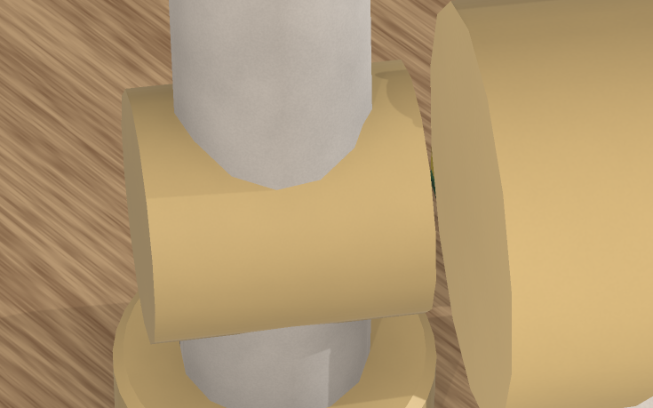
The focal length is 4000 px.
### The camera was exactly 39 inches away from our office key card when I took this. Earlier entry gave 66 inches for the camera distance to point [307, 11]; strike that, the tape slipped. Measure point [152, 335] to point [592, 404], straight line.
23 inches

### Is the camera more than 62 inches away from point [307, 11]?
nope

